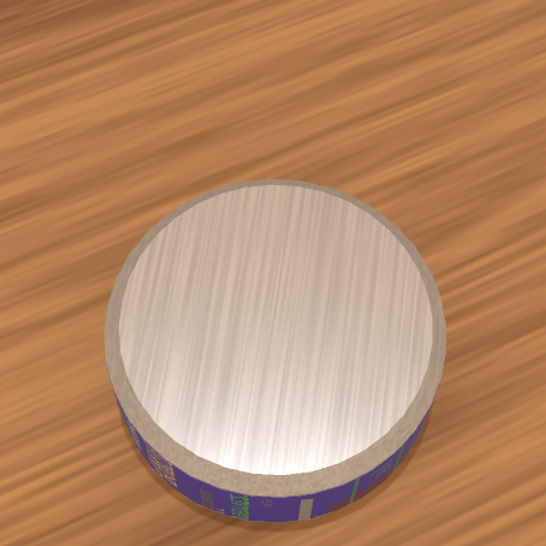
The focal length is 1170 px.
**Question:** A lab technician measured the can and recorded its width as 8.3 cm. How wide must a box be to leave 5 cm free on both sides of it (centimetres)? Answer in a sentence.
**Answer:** That would be 18.3 cm.

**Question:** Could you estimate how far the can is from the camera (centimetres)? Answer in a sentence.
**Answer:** The depth is 28.3 cm.

